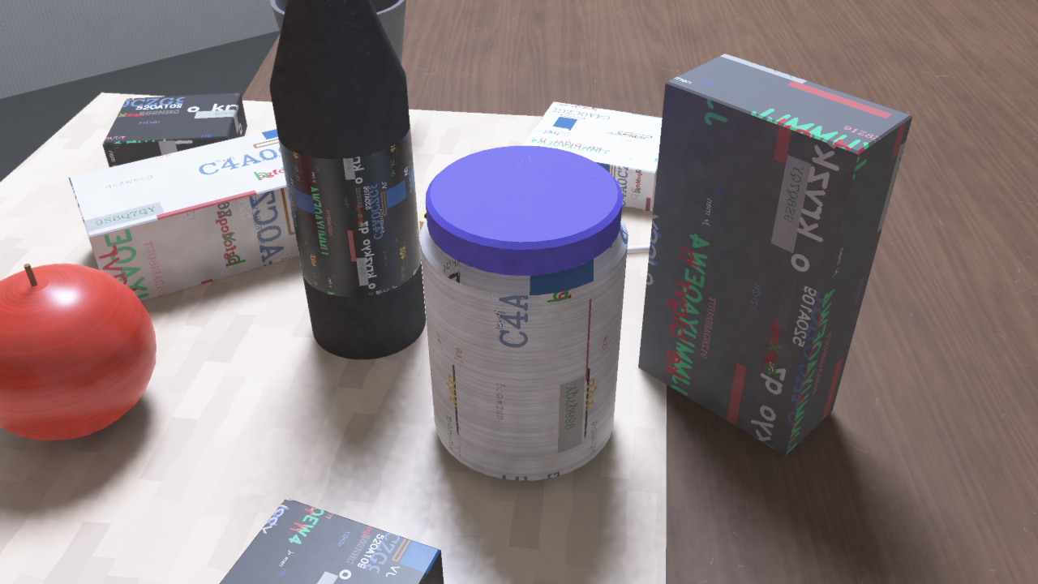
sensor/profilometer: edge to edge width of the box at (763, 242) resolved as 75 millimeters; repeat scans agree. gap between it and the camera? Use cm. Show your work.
Real size ~ 7.5 cm, as given
Endpoints: (652, 226), (866, 284)
Size in pixels = sqrt((866 - 652)**2 + (284 - 226)**2) = 222 px
Focal length ~ 930 px
Distance from the camera = focal length * real size / size in pixels = 930 * 7.5 / 222 = 31.4 cm
